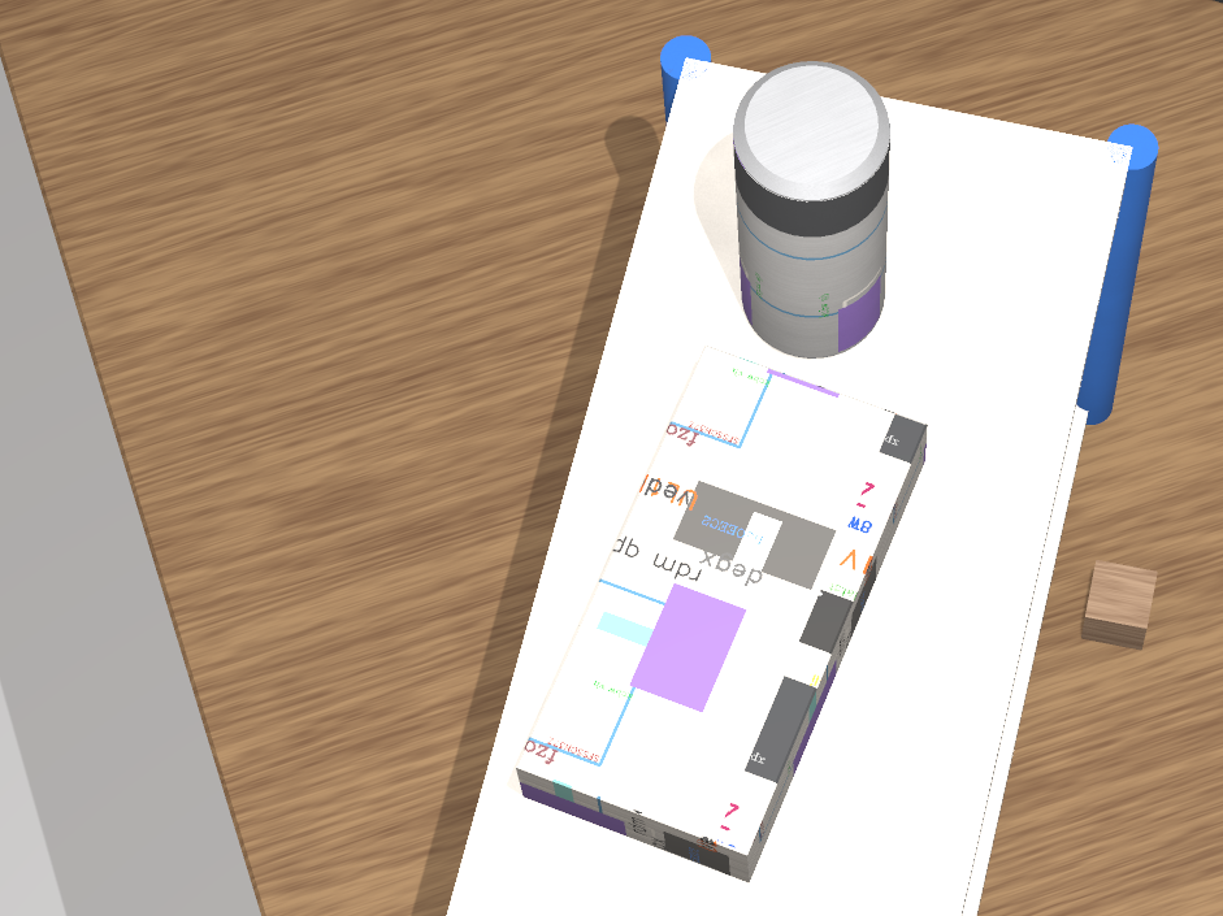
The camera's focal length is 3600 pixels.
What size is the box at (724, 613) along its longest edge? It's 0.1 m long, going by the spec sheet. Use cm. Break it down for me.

Actual size ≈ 10.0 cm (your figure)
So the length is 10.0 cm.
